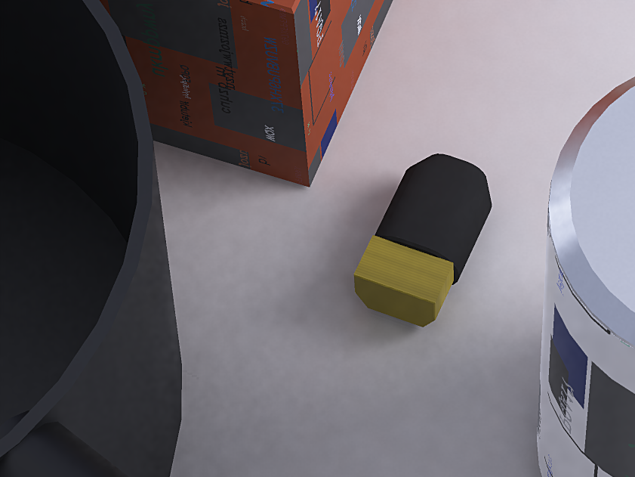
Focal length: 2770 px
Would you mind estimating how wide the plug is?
I'd say 0.9 in.
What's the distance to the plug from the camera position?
25.3 in or so.
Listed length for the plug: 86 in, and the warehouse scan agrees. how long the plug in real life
86 in can't be right. It looks like about 1.6 in.
